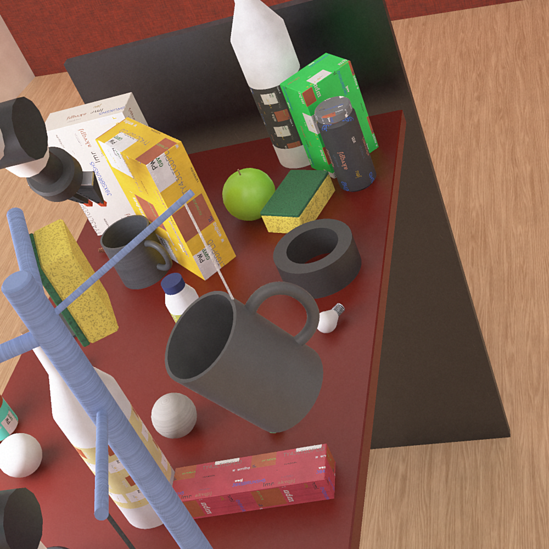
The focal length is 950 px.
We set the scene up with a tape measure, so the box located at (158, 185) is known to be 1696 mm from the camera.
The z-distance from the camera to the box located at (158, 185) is 1696 mm.
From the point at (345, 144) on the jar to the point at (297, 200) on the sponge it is 140 mm.
